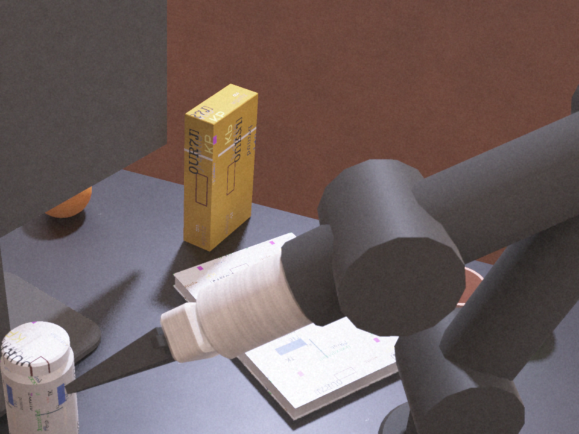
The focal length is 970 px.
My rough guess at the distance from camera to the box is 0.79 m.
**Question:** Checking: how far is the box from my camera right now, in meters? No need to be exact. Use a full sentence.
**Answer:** Measured from the camera, the box is 1.09 m away.

